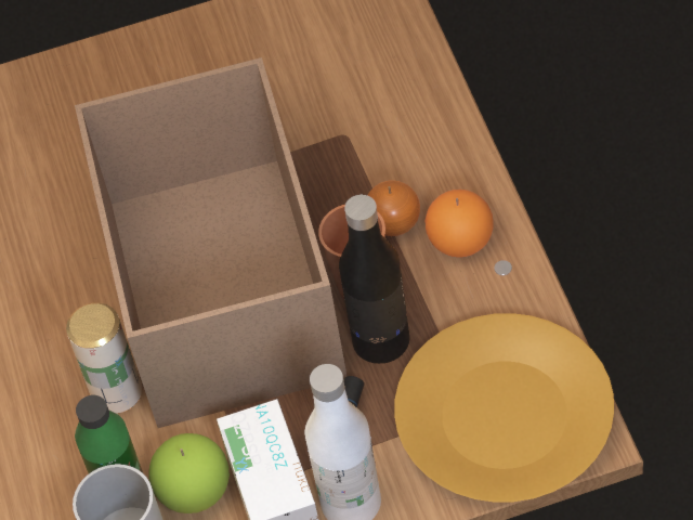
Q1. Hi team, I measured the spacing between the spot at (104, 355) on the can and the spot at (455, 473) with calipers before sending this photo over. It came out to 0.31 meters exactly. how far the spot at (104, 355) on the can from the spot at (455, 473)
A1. 0.31 meters

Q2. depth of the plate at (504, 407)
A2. ~1.81 meters

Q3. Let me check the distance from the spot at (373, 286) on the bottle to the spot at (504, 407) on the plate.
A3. ~0.16 meters

